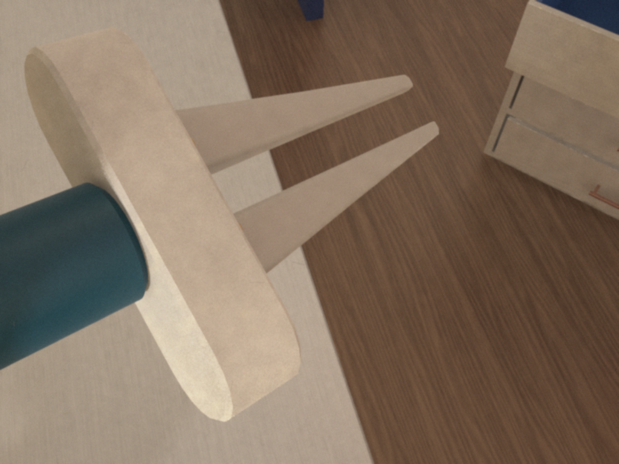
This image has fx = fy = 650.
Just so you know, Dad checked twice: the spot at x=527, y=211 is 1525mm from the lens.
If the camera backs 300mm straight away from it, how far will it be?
1825mm
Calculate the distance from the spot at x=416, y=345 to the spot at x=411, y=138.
1109mm
